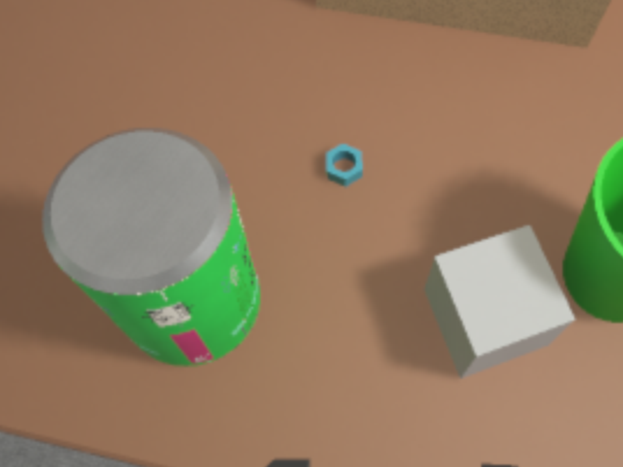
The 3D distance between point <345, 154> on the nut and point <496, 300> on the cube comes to 12.7 centimeters.
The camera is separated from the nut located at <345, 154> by 41.2 centimeters.
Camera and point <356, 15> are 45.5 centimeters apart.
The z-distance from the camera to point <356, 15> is 45.5 centimeters.
